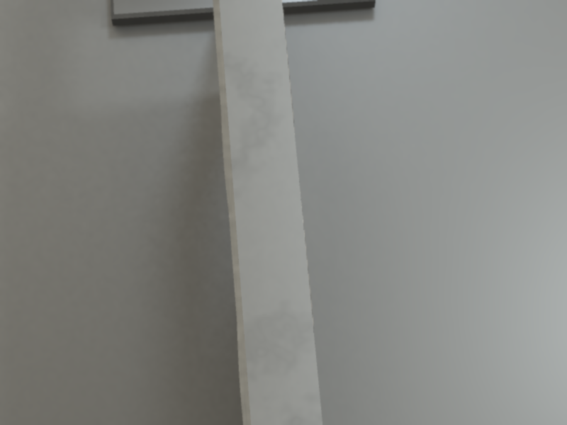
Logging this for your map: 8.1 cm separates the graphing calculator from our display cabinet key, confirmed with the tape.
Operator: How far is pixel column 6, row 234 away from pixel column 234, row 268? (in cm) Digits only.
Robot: 19.2
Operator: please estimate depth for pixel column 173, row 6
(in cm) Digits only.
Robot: 75.8
